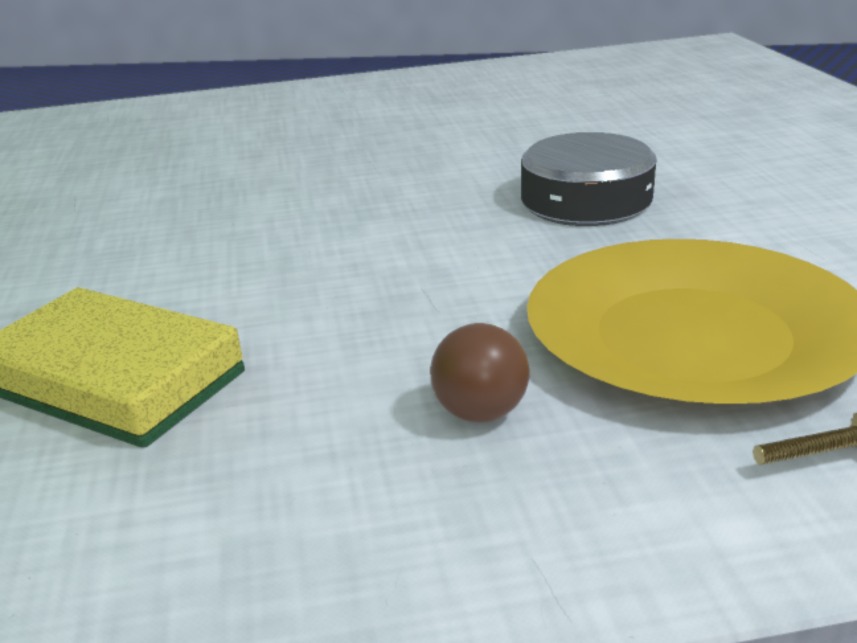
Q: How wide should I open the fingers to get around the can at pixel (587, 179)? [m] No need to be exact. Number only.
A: 0.08
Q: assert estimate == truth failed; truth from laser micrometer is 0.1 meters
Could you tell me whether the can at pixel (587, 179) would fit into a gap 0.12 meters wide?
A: yes
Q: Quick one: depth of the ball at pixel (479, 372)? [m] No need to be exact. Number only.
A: 0.45
